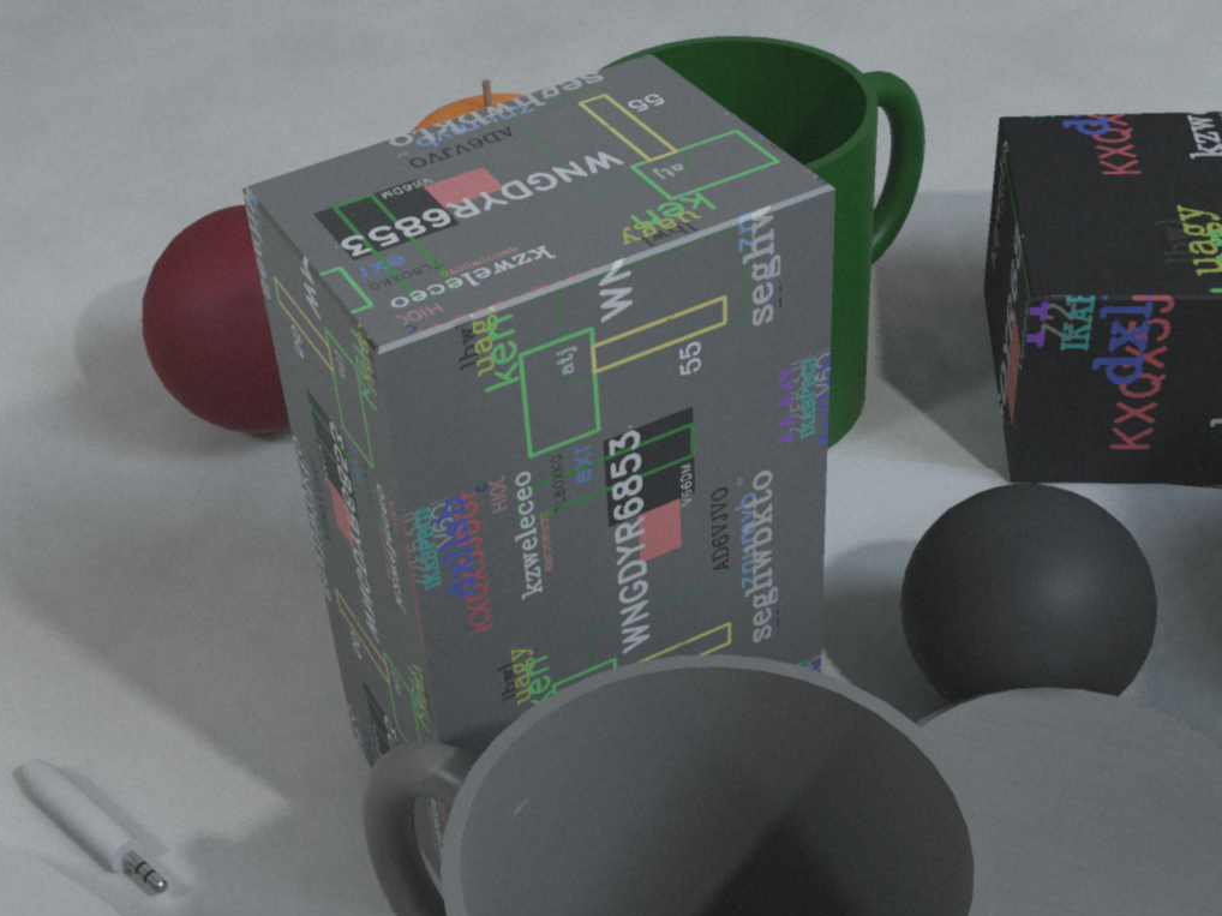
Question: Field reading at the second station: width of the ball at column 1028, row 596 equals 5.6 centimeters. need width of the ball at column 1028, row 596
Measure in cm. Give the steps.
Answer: Physical span ≈ 5.6 cm, as given
There's nothing to calculate: the width is 5.6 cm.
